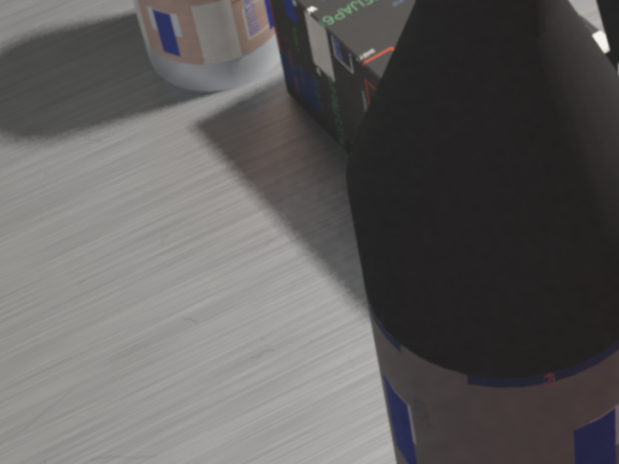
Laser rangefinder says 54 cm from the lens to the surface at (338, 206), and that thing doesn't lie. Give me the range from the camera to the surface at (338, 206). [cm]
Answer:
54
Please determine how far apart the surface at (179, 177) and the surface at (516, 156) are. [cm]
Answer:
26
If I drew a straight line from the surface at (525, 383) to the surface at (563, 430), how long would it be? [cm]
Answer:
2
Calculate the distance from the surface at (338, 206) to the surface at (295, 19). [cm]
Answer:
6
